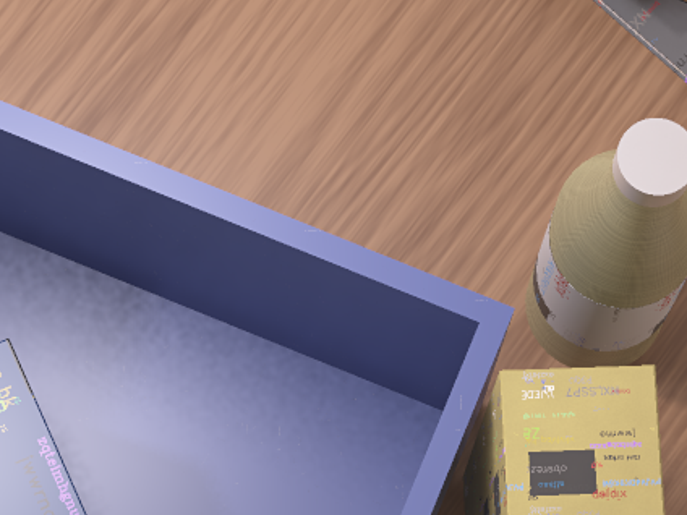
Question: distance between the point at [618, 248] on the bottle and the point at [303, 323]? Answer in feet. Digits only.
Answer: 0.5

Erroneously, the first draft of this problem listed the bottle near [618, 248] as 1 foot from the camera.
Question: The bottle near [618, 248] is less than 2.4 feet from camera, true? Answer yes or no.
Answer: No

